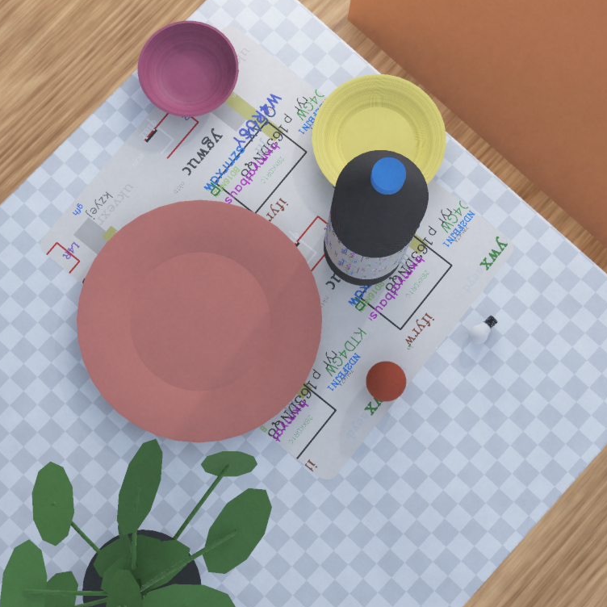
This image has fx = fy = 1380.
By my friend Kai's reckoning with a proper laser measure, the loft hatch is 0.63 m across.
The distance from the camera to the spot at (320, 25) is 1.56 m.
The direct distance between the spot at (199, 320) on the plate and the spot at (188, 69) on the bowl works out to 0.29 m.
